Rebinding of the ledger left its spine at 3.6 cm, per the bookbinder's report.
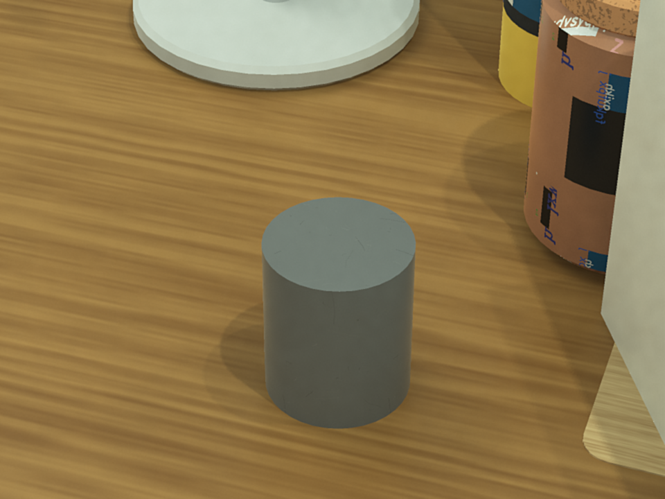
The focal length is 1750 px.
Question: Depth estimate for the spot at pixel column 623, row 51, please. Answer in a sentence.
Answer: It's 68.2 cm away.

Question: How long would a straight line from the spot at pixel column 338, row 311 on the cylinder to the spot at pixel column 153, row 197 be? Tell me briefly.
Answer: About 18.3 cm apart.

